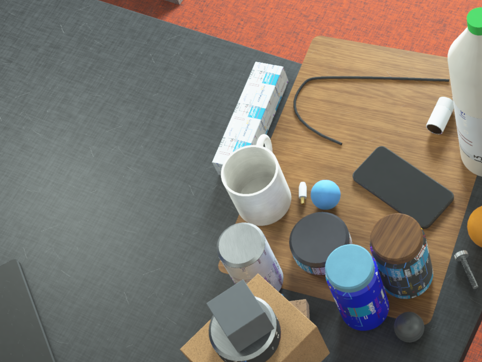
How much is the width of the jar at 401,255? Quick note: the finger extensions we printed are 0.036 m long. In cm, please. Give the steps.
Depth ≈ 136.5 cm
Endpoints: (376, 264), (428, 247)
Size in pixels = √((428 − 376)² + (264 − 247)²) = 55 px
Focal length ≈ 1070 px
True size = depth × size in pixels / focal length = 136.5 × 55 / 1070 = 7.0 cm
